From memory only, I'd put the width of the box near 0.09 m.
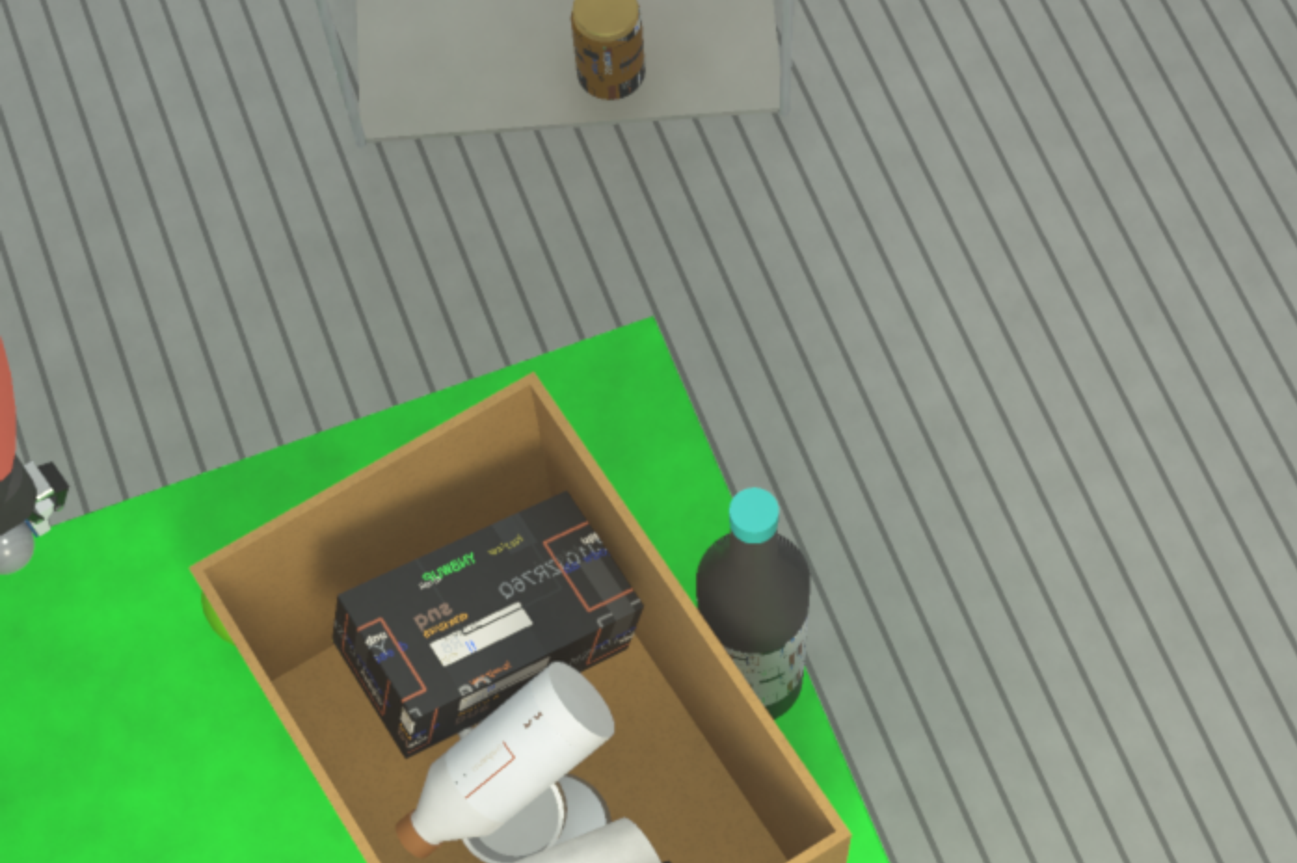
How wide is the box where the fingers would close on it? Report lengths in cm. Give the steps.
Distance from the camera: about 147.5 cm
Edge pixels: (448, 544), (520, 689)
Size in the image = sqrt((520 - 448)^2 + (689 - 544)^2) = 162 px
Focal length: about 2240 px
Actual size = distance from the camera * size in the image / focal length = 147.5 * 162 / 2240 = 10.7 cm
